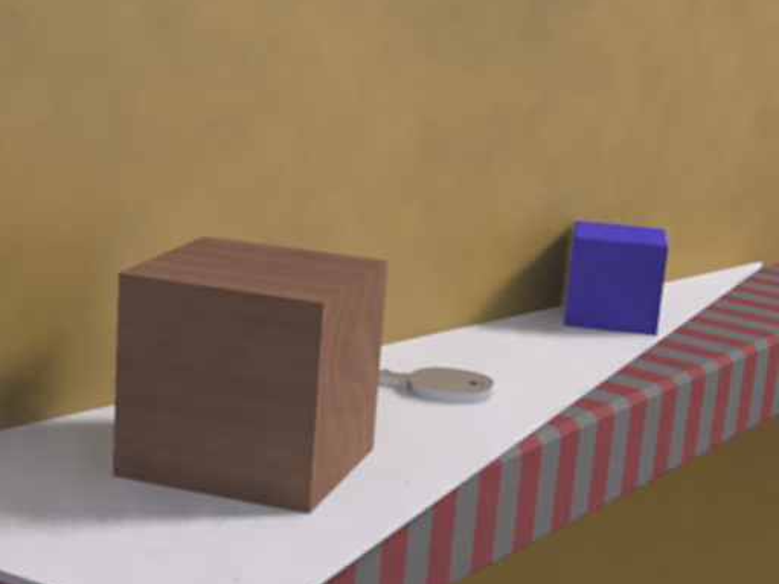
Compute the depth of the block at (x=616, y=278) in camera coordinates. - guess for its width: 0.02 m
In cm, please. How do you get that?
Actual size ≈ 2.6 cm
Edge pixels: (569, 272), (663, 283)
Size in the image = √((663 − 569)² + (283 − 272)²) = 95 px
Focal length ≈ 1510 px
Depth = focal length × actual size ÷ size in the image = 1510 × 2.6 ÷ 95 = 41.3 cm
